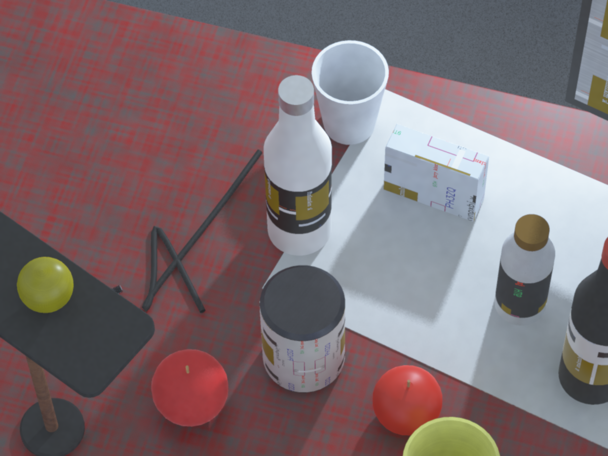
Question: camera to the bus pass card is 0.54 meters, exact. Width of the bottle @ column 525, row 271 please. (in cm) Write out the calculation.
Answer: Distance ≈ 186.4 cm
Edge pixels: (499, 265), (552, 274)
Span in the image = √((552 − 499)² + (274 − 265)²) = 54 px
Focal length ≈ 2120 px
True span = distance × span in the image / focal length = 186.4 × 54 / 2120 = 4.7 cm
